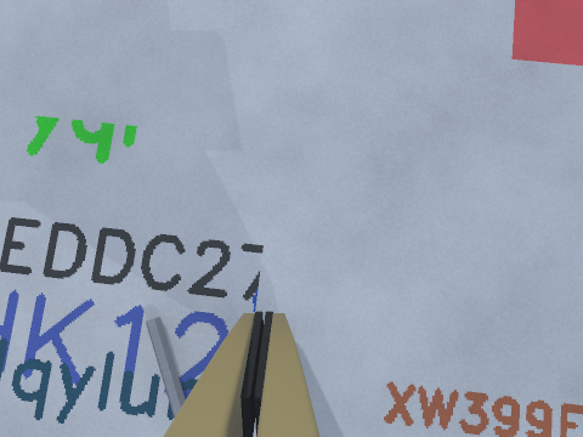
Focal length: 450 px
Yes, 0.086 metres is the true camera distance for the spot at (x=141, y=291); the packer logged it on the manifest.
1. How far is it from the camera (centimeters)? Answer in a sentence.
The answer is 8.6 cm.
